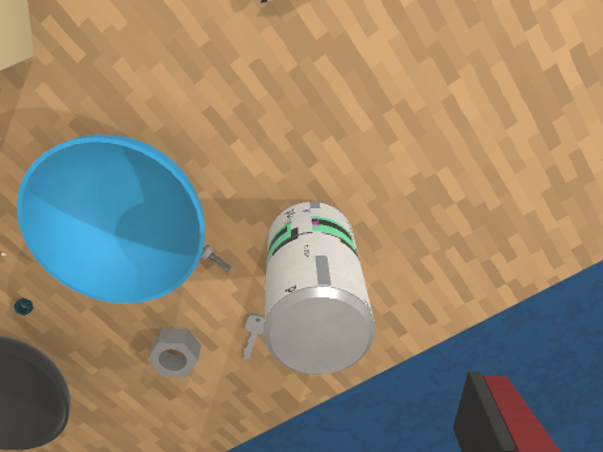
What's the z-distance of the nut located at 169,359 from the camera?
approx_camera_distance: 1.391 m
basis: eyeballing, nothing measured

about 0.456 m

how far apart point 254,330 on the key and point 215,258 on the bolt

about 0.082 m

